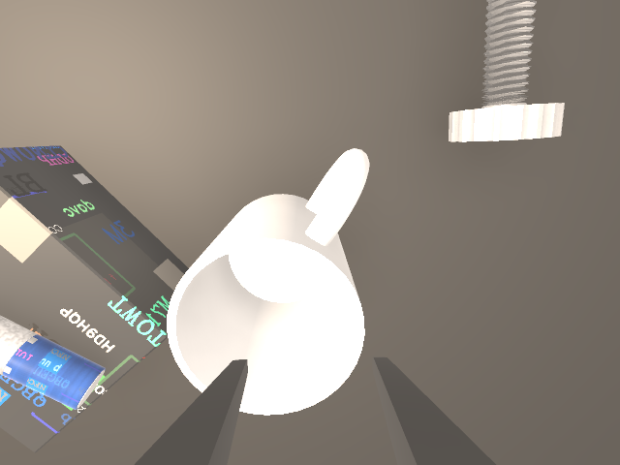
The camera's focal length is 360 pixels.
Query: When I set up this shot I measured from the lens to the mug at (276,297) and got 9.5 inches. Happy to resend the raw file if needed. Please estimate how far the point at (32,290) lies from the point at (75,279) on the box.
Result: Roughly 0.8 inches
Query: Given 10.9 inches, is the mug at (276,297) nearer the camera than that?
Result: Yes
